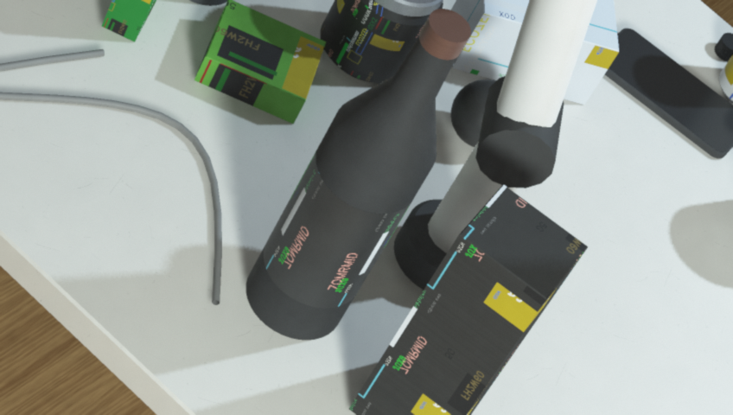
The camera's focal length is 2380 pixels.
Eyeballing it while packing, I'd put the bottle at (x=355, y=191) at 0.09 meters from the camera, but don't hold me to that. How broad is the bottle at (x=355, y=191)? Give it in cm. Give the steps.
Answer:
Distance from the camera ≈ 164.6 cm
Opposite edges: (318, 146), (413, 198)
Apparent size = sqrt((413 - 318)^2 + (198 - 146)^2) = 108 px
True size = distance from the camera * apparent size / focal length = 164.6 * 108 / 2380 = 7.5 cm
